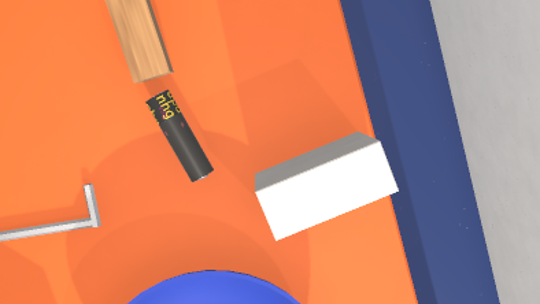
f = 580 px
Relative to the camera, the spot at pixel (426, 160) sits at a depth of 1343 millimetres.
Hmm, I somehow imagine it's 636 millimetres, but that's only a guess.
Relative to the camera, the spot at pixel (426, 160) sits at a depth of 1343 millimetres.
